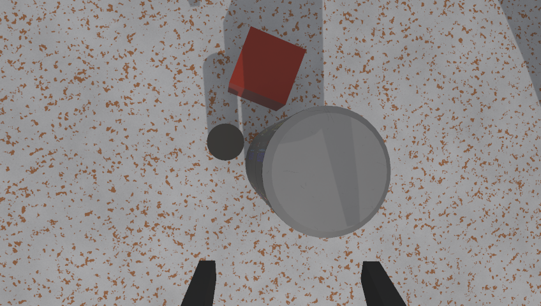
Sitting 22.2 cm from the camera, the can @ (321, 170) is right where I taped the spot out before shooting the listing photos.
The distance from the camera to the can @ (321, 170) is 22.2 cm.
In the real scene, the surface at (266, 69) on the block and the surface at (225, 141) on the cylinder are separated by 7.1 cm, point to point.
